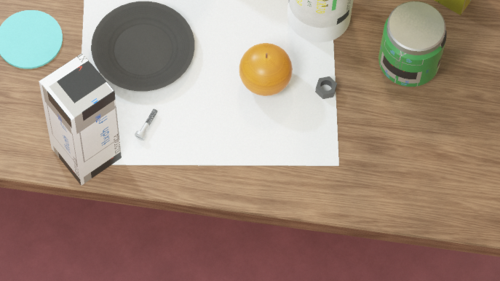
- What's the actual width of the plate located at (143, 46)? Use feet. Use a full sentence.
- Width-wise, the plate located at (143, 46) comes in at 0.5 ft.
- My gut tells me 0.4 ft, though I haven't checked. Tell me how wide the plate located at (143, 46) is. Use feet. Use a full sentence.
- In reality, the plate located at (143, 46) is 0.5 ft wide.
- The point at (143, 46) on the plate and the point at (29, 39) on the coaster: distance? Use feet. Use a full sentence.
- Between the point at (143, 46) on the plate and the point at (29, 39) on the coaster, the distance is 0.5 ft.
